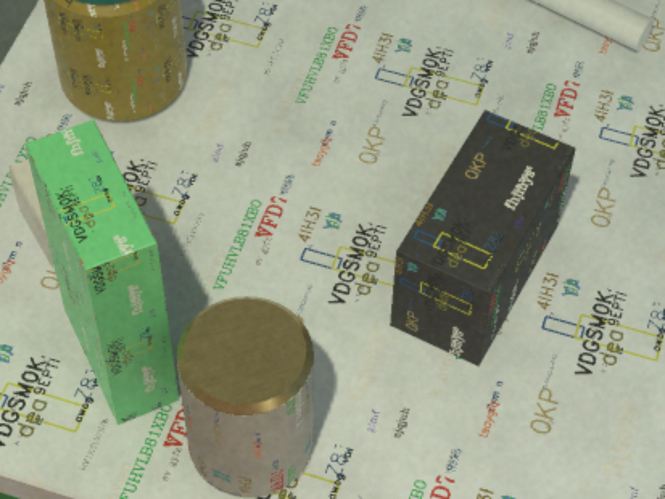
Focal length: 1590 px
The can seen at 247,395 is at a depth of 33 in.
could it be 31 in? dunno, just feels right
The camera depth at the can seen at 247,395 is 33 in.
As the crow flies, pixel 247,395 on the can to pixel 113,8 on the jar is 11 in.
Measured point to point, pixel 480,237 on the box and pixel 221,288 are 7 in apart.
